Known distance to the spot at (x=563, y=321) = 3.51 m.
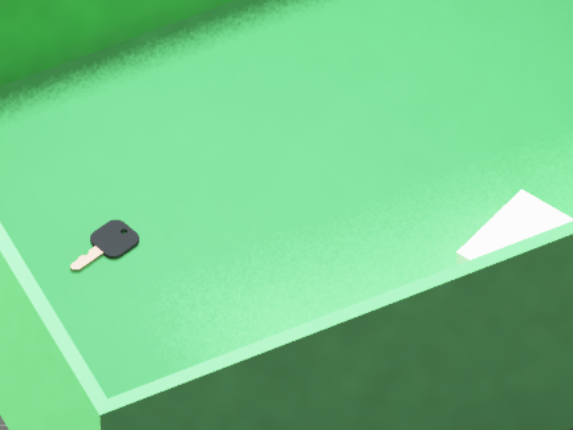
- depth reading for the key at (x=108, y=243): 3.66 m
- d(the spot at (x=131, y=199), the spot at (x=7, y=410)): 0.17 m
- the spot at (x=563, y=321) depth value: 3.51 m
